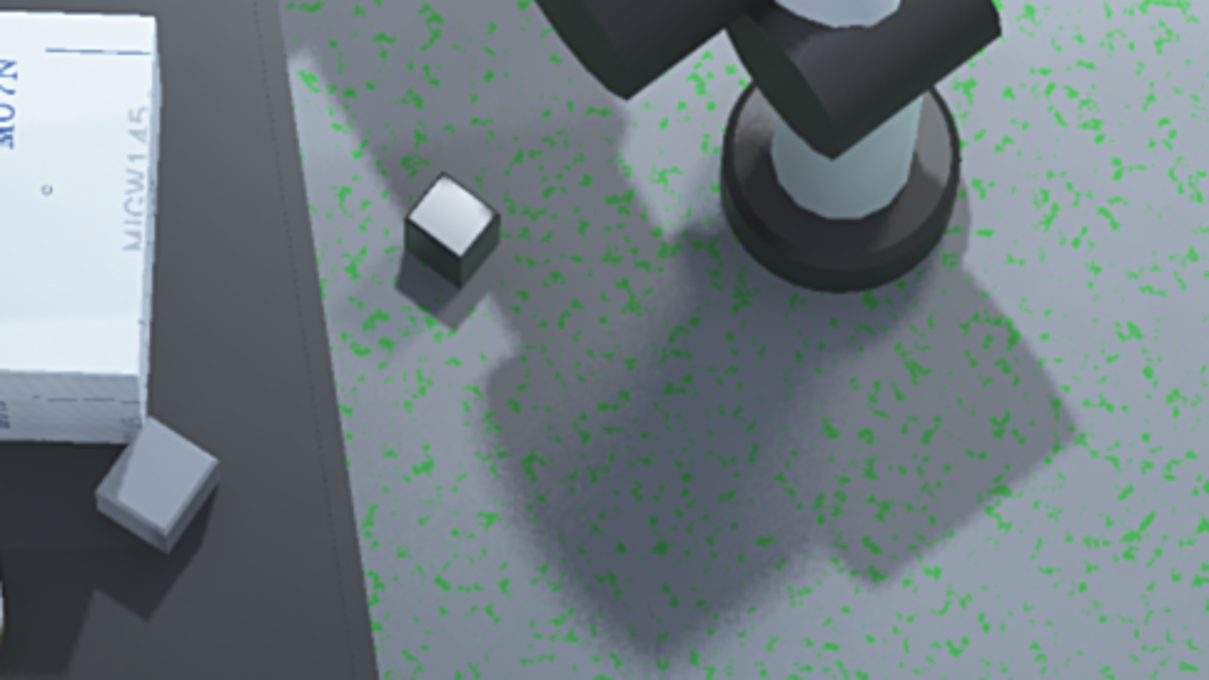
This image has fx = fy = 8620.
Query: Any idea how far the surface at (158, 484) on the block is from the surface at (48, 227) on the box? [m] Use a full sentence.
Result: From the surface at (158, 484) on the block to the surface at (48, 227) on the box it is 0.09m.
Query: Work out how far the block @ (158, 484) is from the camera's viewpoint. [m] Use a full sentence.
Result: The range from the camera to the block @ (158, 484) is 2.71m.
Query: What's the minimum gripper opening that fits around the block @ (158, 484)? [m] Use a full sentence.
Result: The physical width of the block @ (158, 484) comes out to 0.03m.
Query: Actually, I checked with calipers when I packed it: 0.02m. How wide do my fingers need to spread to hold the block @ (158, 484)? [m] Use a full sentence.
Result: The width of the block @ (158, 484) is 0.02m.
